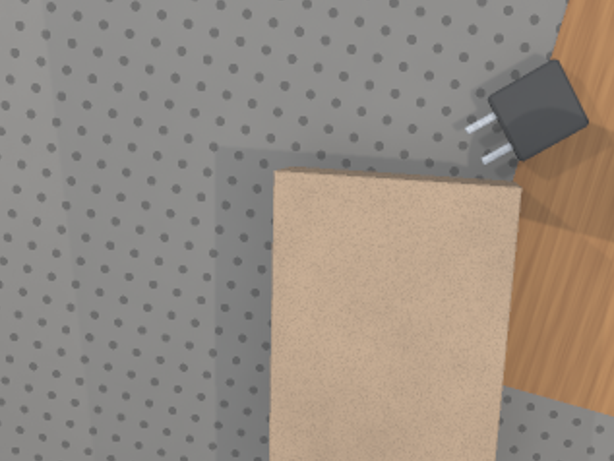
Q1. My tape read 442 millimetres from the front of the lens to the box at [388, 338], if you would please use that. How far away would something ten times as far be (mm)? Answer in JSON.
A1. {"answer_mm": 4420}

